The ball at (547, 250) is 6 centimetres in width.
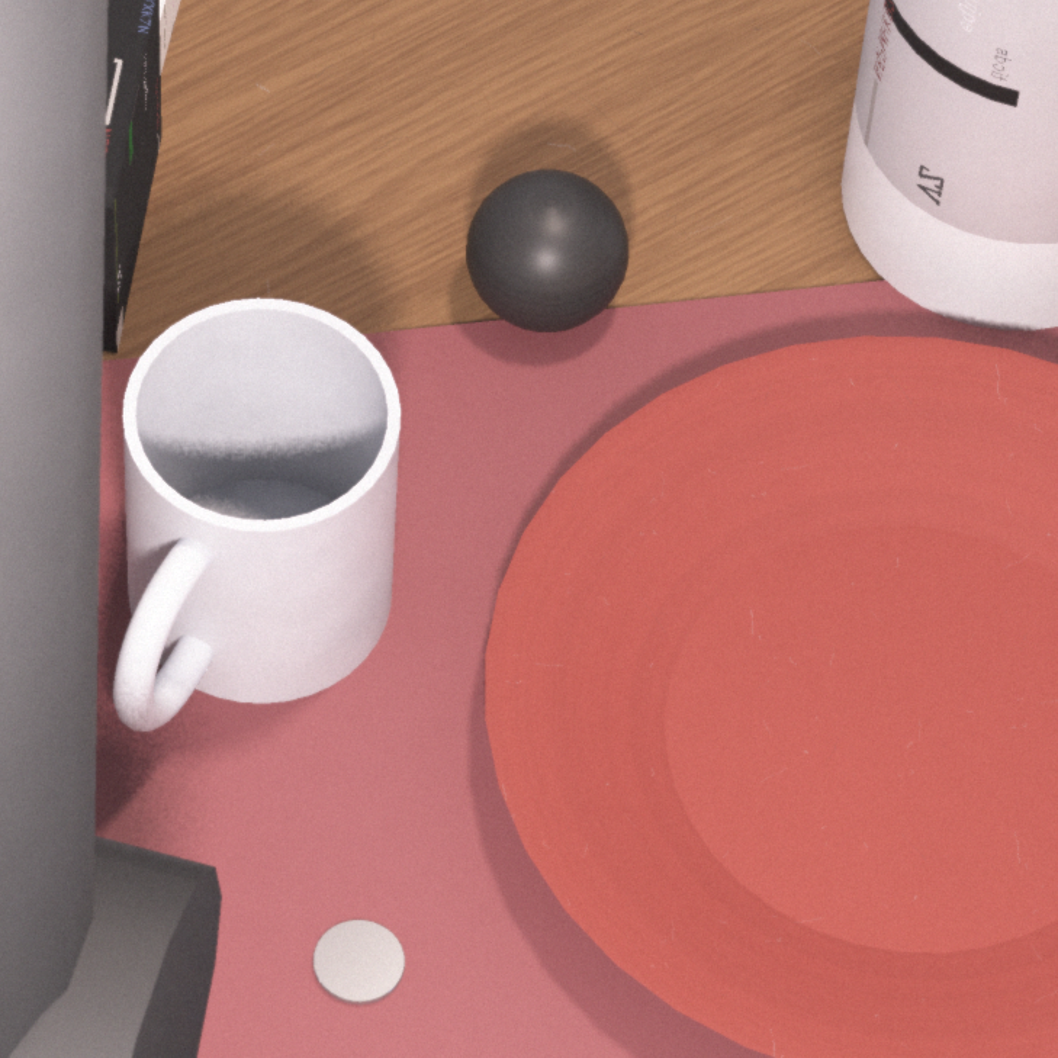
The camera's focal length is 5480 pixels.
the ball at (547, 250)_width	6 centimetres.
